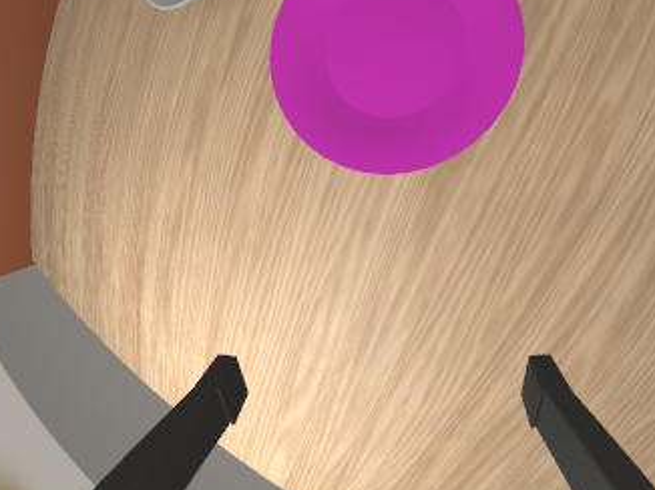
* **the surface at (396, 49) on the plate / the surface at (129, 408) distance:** 2691 millimetres.
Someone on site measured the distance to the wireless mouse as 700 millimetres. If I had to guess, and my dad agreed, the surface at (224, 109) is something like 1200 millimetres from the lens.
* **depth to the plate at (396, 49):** 283 millimetres.
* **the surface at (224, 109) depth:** 376 millimetres.
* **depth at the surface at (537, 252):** 273 millimetres.
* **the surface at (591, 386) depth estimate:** 272 millimetres.
